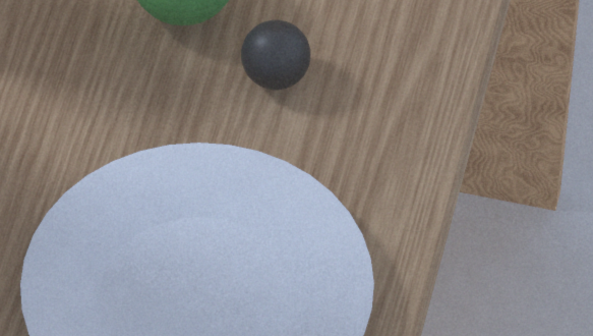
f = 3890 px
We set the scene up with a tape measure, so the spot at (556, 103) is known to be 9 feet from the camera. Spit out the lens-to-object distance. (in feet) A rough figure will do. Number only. 9
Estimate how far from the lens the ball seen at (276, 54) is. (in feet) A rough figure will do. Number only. 7
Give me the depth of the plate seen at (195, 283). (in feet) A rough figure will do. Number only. 7
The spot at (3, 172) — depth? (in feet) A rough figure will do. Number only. 7
